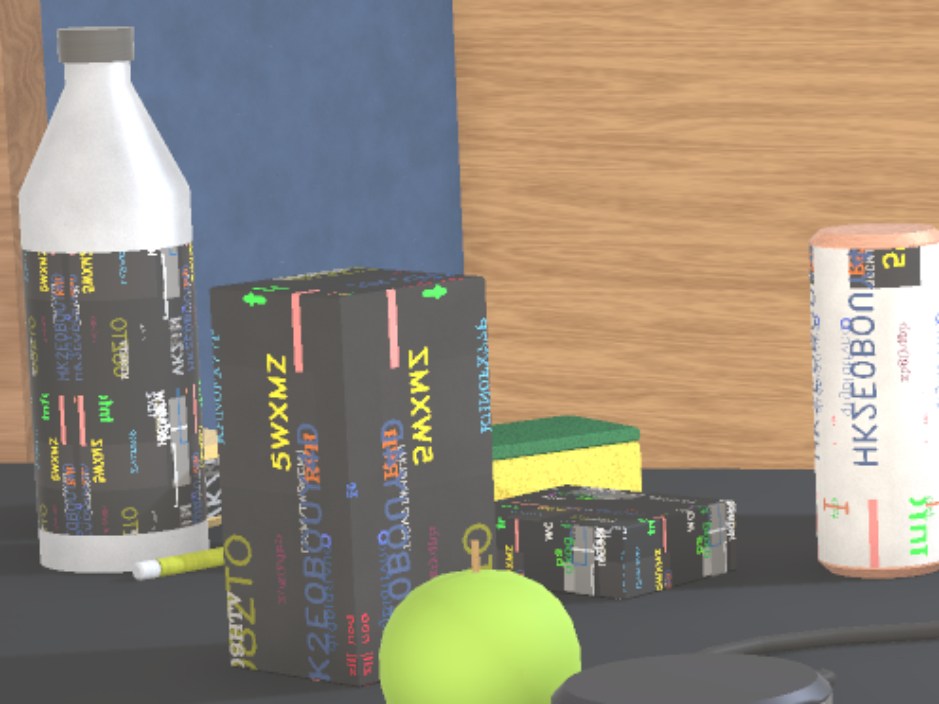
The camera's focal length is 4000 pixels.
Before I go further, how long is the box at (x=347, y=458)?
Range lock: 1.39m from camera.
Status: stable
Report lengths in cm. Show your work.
Distance from the camera = 139.0 cm (from the question)
Endpoints: (346, 269), (364, 685)
Size in the image = √((364 - 346)² + (685 - 269)²) = 416 px
Actual size = distance from the camera × size in the image / focal length = 139.0 × 416 / 4000 = 14.5 cm
